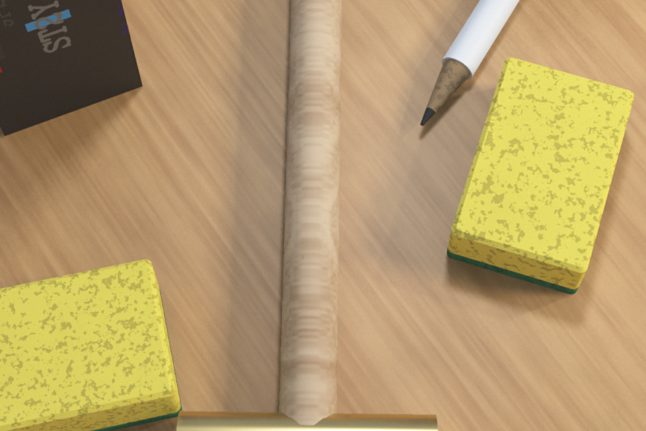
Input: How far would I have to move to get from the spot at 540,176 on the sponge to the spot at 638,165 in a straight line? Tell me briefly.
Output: I get 0.06 meters.
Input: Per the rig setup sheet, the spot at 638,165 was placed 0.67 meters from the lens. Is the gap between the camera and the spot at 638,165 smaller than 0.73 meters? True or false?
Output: True.
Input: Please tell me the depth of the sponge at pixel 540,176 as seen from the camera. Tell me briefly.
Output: The depth is 0.63 meters.
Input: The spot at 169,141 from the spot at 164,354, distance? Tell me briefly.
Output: I get 0.12 meters.
